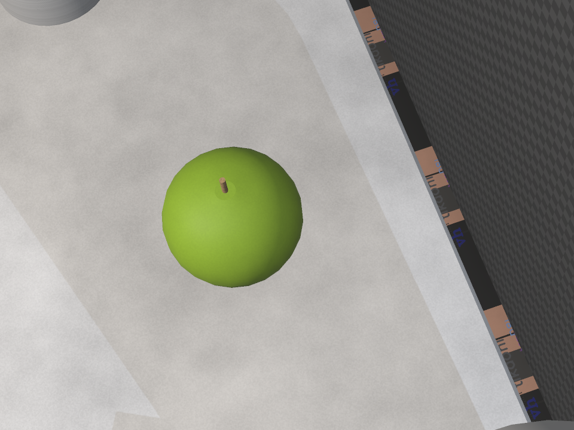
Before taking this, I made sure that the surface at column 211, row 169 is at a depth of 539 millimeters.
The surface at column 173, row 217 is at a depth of 541 millimeters.
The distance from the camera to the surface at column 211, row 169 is 539 millimeters.
